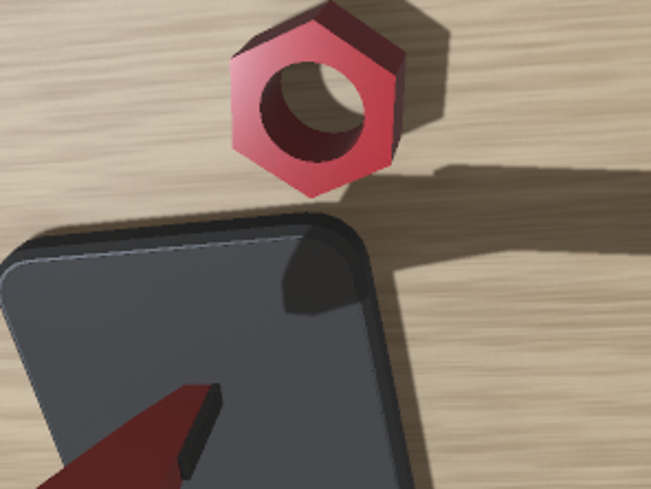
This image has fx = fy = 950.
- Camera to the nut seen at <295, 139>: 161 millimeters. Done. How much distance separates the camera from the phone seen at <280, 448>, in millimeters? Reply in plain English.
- The depth is 191 millimeters.
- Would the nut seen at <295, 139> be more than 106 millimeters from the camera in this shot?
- yes
